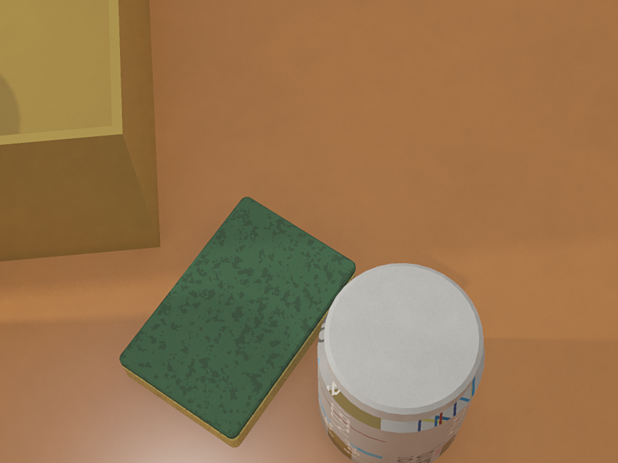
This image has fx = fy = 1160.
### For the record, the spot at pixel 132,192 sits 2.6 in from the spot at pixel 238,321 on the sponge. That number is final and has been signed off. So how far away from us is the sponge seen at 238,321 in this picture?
roughly 18.2 in

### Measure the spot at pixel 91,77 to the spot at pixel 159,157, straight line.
roughly 2 in

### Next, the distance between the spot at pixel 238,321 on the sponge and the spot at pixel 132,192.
2.6 in

